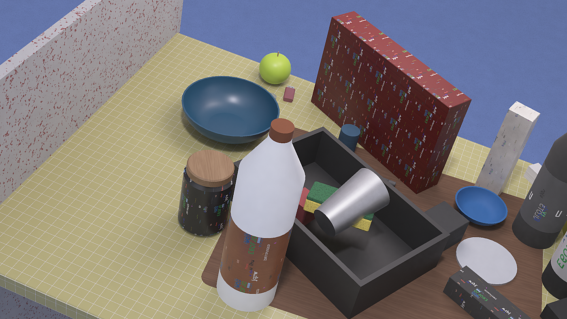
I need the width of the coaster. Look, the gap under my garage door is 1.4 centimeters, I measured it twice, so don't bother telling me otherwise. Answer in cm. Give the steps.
Distance ~ 133.5 cm
Opposite edges: (458, 244), (514, 275)
Apparent size = sqrt((514 - 458)**2 + (275 - 244)**2) = 64 px
Focal length ~ 810 px
Actual size = distance * apparent size / focal length = 133.5 * 64 / 810 = 10.5 cm
